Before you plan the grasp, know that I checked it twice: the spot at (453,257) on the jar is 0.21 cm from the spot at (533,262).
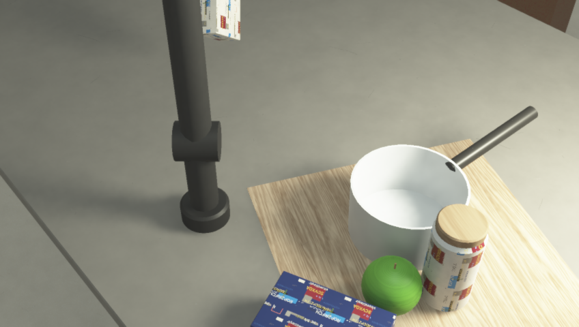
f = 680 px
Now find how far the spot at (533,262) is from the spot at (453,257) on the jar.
That 0.21 cm doesn't fit this picture. I'd estimate 0.213 m.

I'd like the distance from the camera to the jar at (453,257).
0.844 m.

